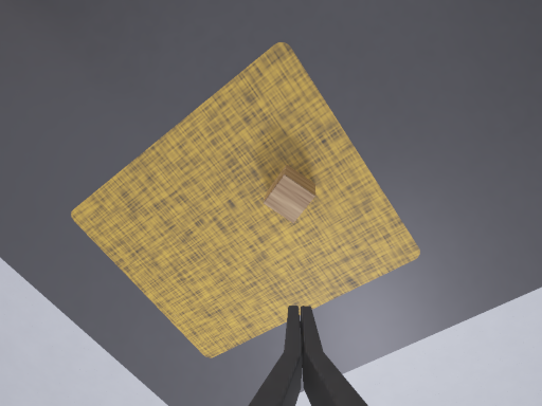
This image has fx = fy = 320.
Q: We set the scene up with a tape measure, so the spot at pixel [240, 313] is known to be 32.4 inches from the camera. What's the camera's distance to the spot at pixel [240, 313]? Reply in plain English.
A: 32.4 inches.
